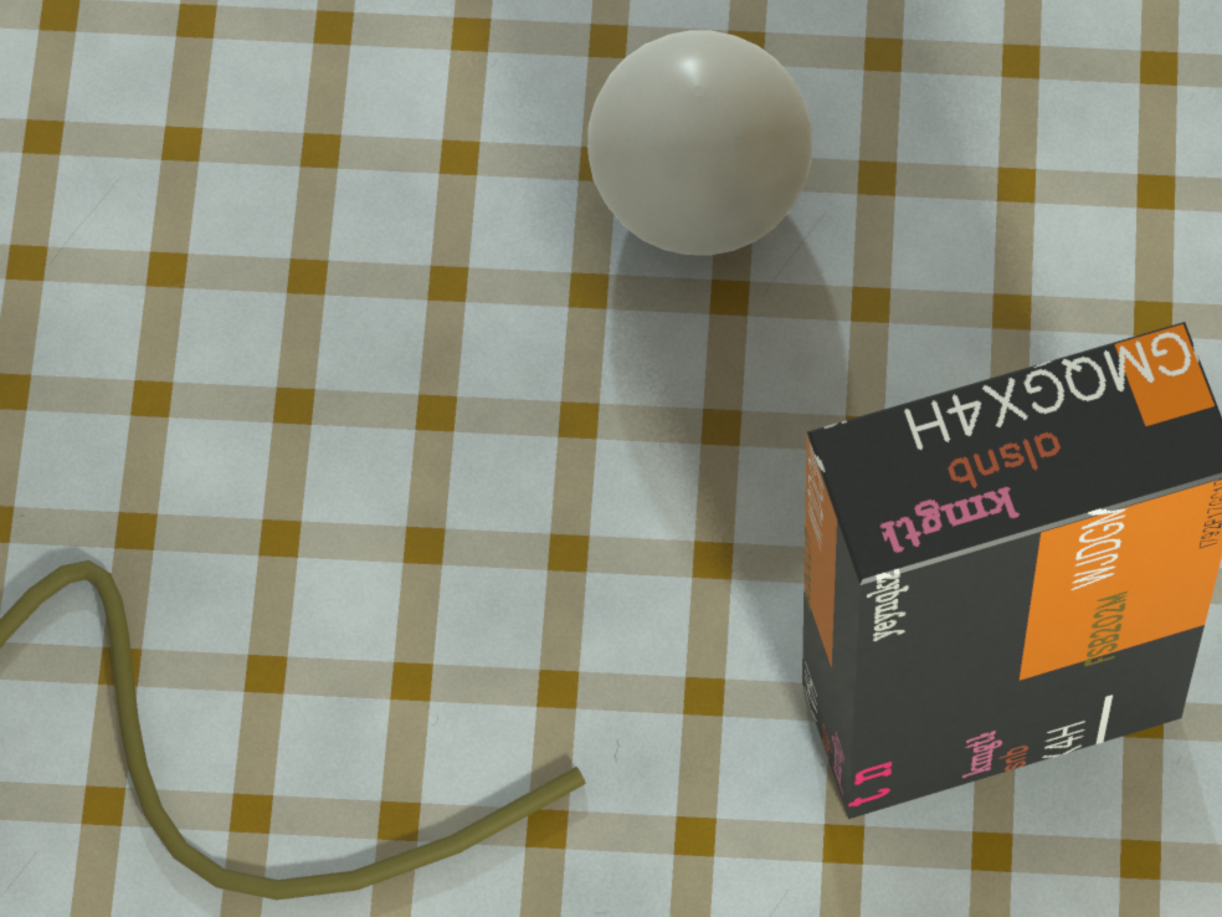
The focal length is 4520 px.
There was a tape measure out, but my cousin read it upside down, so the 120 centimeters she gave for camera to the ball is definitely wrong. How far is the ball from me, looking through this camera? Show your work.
Actual size ≈ 5.6 cm
Endpoints: (588, 142), (811, 142)
Apparent size = 811 − 588 = 223 px
Distance from the camera = focal length × actual size ÷ apparent size = 4520 × 5.6 ÷ 223 = 113.5 cm
